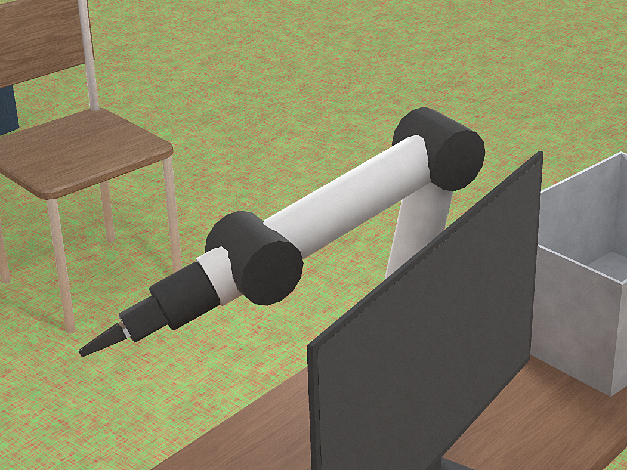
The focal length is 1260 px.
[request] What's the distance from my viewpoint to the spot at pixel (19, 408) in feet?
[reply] 10.9 ft
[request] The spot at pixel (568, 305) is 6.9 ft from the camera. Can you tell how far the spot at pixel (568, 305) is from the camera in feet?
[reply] 6.9 ft
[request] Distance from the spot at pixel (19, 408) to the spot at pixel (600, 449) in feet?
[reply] 6 ft
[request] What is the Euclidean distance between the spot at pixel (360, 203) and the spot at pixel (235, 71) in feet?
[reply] 12.2 ft
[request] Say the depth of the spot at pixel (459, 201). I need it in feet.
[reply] 14.1 ft
